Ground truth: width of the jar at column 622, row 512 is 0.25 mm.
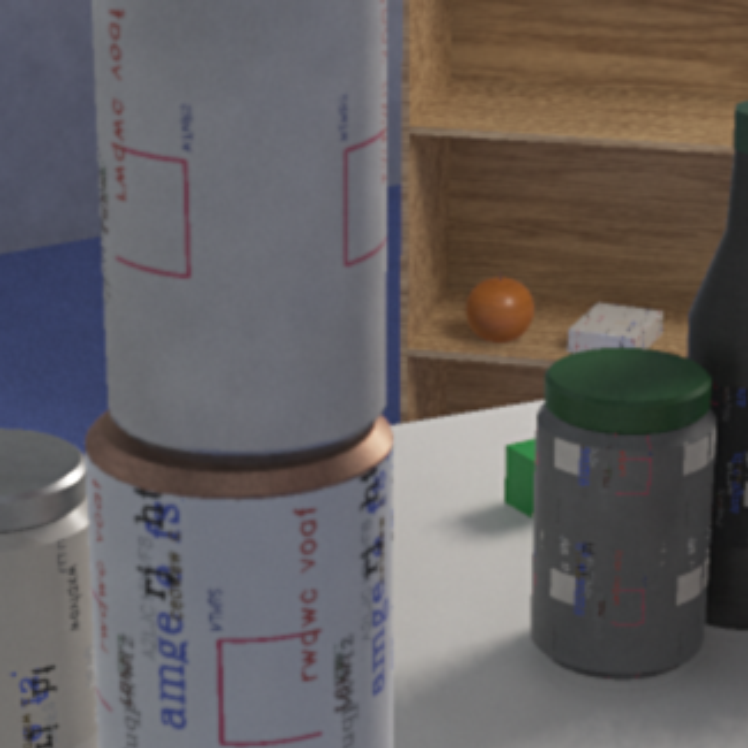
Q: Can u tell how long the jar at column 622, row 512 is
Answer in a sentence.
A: I make the jar at column 622, row 512 about 141 mm.
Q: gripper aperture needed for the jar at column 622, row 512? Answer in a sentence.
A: 0.25 mm can't be right. It looks like about 74 mm.
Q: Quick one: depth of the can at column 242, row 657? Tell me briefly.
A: 628 mm or so.
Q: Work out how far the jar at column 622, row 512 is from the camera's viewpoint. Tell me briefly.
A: Roughly 1123 mm.
